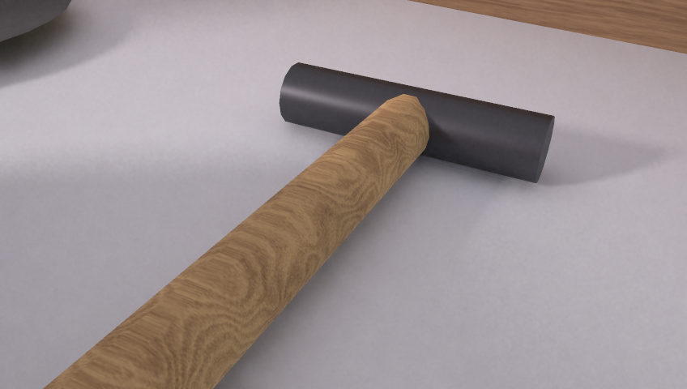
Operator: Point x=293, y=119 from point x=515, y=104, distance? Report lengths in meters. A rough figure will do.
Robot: About 0.12 m
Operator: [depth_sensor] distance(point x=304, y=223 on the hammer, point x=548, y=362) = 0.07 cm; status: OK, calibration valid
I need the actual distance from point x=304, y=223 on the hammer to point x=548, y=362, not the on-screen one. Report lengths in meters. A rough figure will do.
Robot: It looks closer to 0.07 m, so I'd double-check that 0.07 cm.
